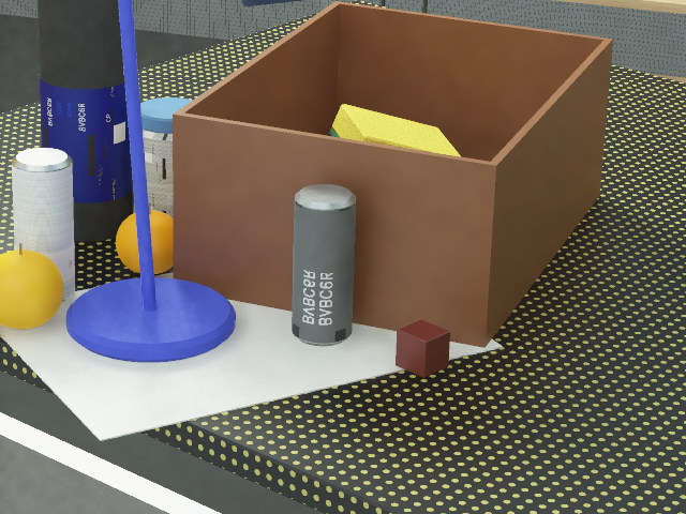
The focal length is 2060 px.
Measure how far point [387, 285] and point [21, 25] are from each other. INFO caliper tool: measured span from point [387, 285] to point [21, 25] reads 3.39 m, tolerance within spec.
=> 3.39 m
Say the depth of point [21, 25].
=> approx. 4.93 m
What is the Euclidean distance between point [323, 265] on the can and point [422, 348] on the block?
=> approx. 0.1 m
